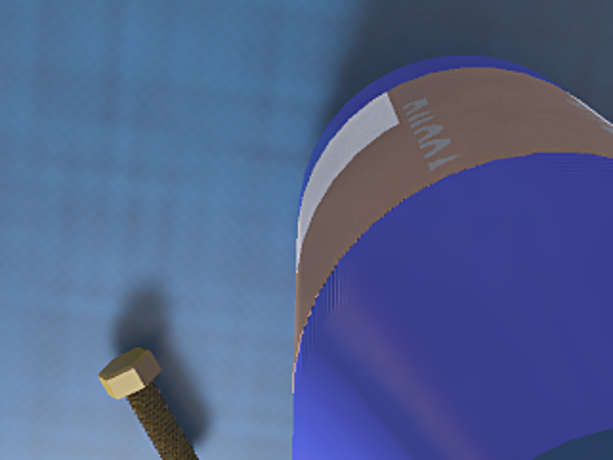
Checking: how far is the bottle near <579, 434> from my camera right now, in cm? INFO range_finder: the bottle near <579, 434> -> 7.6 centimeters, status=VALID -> 7.6 centimeters
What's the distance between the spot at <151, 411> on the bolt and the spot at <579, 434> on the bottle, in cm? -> Roughly 11.1 centimeters
